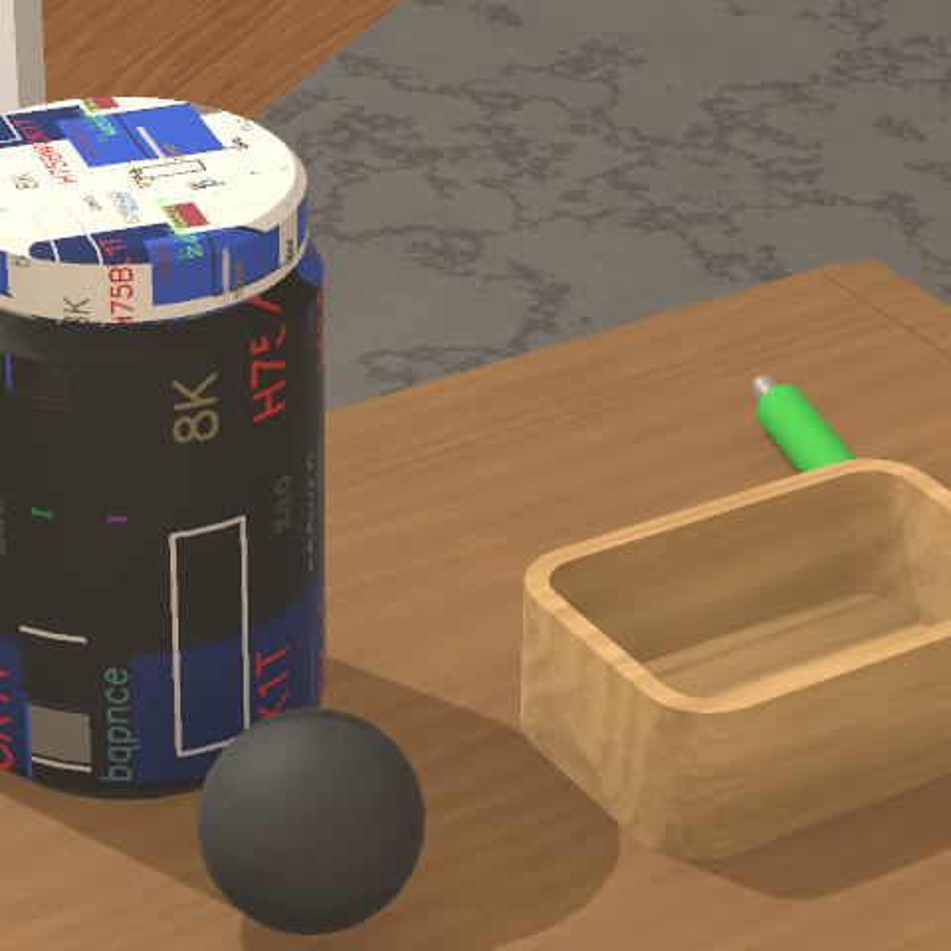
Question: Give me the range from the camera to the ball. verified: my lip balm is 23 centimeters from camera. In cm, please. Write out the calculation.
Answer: Physical size ≈ 3.9 cm
Opposite edges: (197, 821), (424, 821)
Size in the image = 424 − 197 = 227 px
Focal length ≈ 3590 px
Distance from the camera = focal length × physical size ÷ size in the image = 3590 × 3.9 ÷ 227 = 61.7 cm
